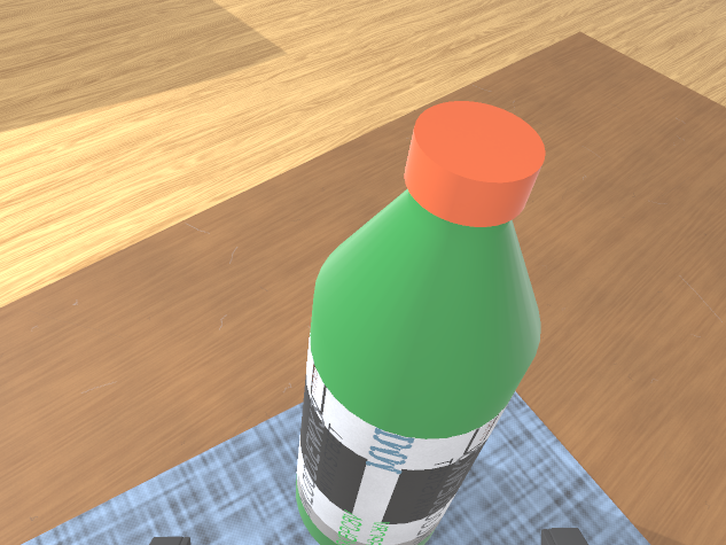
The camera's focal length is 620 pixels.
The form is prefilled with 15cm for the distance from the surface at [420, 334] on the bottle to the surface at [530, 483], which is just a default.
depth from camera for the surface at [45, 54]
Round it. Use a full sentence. The camera is separated from the surface at [45, 54] by 179cm.
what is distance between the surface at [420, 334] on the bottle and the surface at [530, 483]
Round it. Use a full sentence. Going straight from the surface at [420, 334] on the bottle to the surface at [530, 483] covers 18cm.
